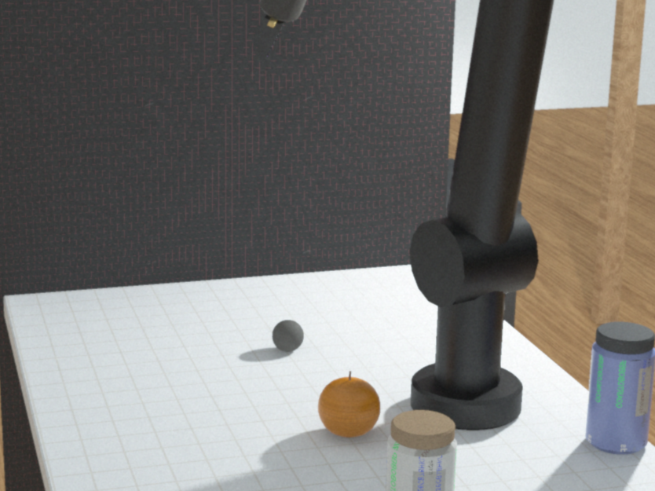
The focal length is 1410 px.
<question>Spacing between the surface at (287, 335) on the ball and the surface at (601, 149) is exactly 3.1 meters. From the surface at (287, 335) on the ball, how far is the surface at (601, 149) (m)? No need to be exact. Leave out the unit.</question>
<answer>3.1</answer>
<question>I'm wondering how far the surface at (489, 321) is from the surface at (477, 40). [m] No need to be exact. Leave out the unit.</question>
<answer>0.2</answer>
